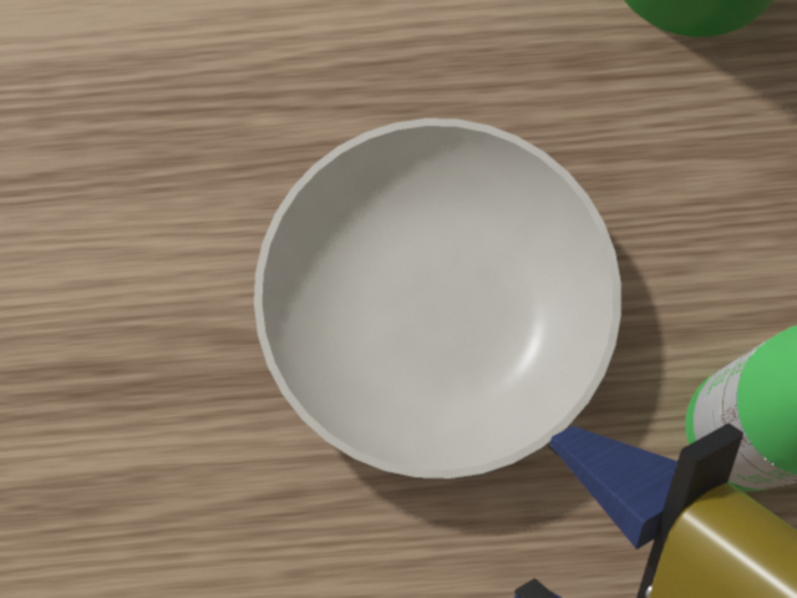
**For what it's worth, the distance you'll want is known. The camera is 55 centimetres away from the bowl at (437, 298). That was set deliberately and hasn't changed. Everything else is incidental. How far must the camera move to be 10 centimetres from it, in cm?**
45 centimetres

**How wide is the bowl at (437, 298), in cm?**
14.4 centimetres

